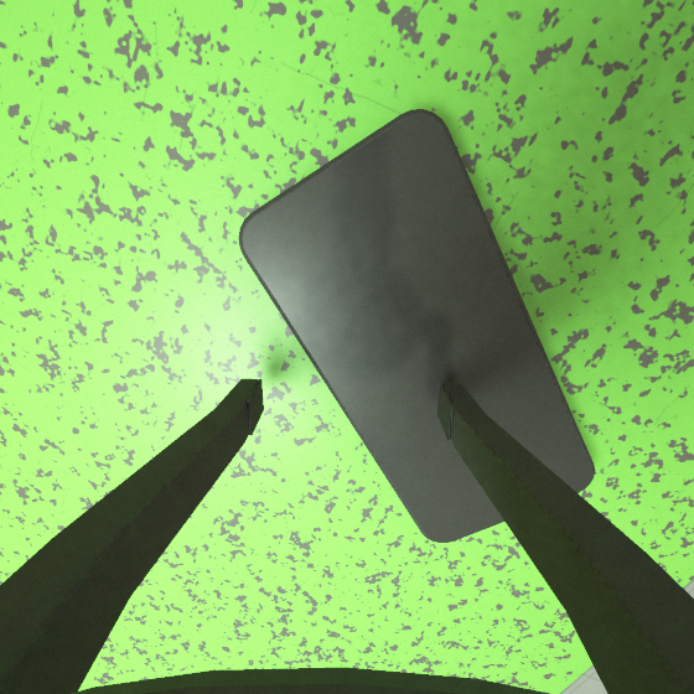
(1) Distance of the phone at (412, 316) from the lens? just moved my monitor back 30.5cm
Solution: ~12.8cm
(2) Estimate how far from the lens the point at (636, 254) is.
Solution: ~12.6cm
